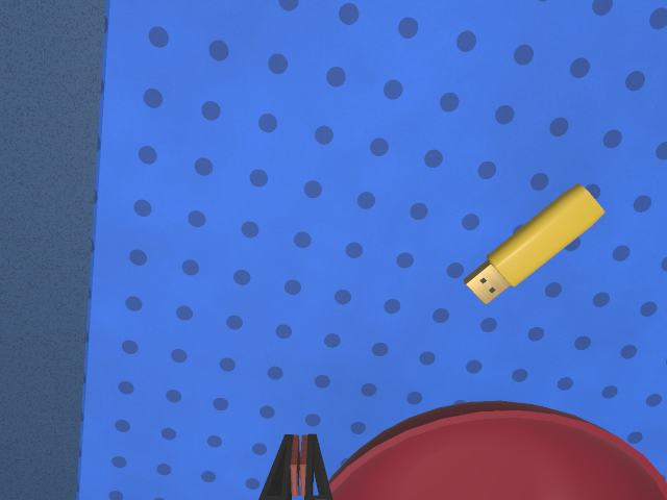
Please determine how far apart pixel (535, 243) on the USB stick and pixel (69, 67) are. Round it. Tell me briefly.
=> Close to 41 in.
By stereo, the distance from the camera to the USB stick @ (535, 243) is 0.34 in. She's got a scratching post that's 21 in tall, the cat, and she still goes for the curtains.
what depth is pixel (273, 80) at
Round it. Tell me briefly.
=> Maybe 7 in.
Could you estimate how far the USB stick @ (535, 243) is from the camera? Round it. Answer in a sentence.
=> 0.34 in can't be right. It looks like about 7 in.
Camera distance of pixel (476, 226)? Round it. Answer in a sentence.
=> I'd estimate 8 in.
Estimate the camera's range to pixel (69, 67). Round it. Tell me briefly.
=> About 39 in.
